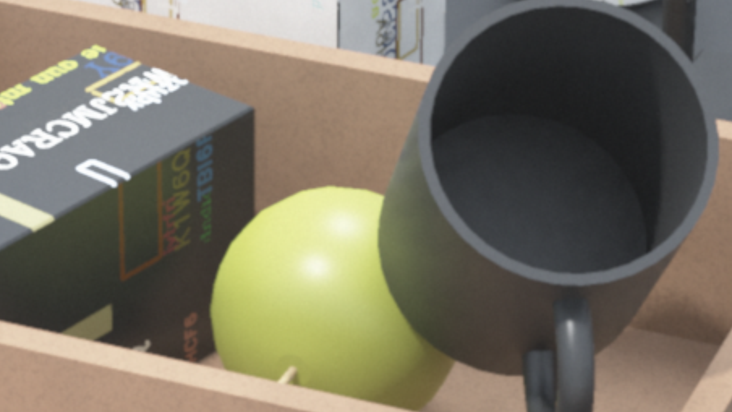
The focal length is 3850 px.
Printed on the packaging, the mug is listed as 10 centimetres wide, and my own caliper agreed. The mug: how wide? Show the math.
Real span ~ 10.0 cm (as stated)
There's nothing to calculate: the width is 10.0 cm.
